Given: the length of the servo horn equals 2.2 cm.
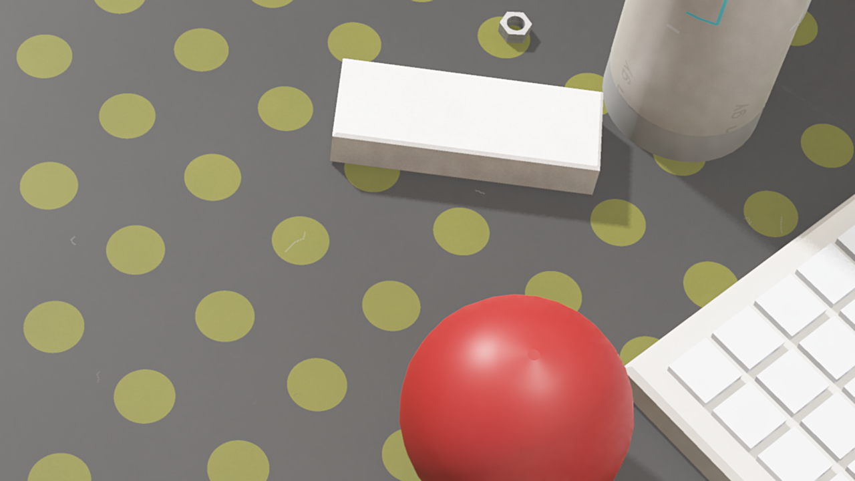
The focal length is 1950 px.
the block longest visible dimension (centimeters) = 8.6
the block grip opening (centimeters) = 3.4
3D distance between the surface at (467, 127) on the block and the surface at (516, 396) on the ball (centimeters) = 13.3
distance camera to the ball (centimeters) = 52.3
